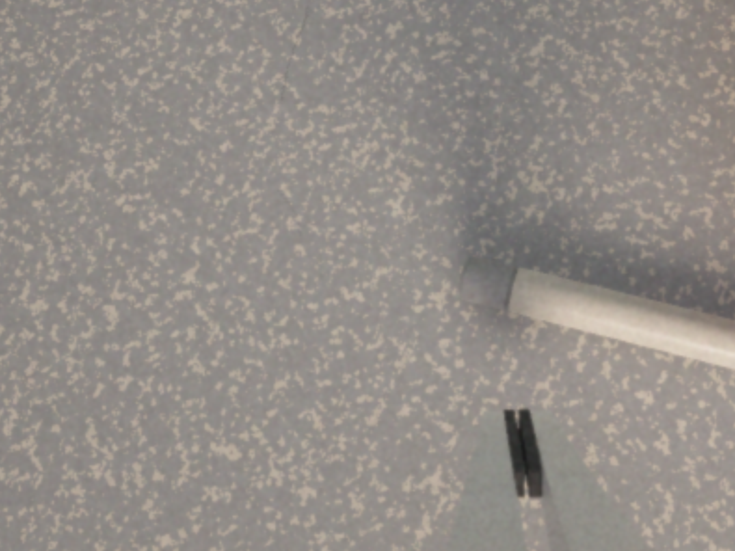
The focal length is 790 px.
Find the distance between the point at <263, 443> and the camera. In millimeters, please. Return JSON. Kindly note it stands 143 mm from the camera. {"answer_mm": 143}
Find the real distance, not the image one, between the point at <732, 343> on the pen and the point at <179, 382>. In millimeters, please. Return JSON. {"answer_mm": 96}
